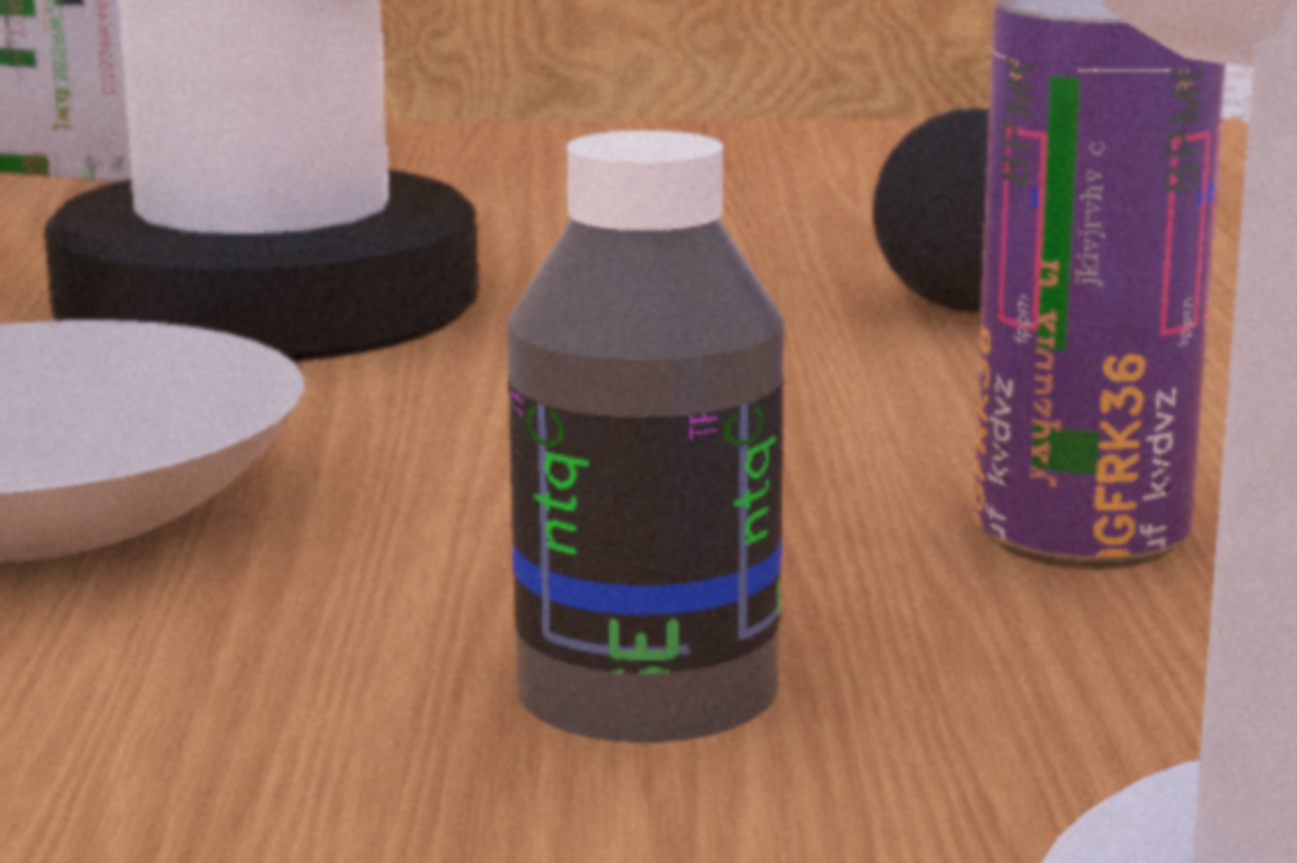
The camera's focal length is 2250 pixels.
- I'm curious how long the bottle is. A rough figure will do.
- 12 cm
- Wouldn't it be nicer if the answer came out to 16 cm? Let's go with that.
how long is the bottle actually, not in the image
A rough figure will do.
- 12 cm
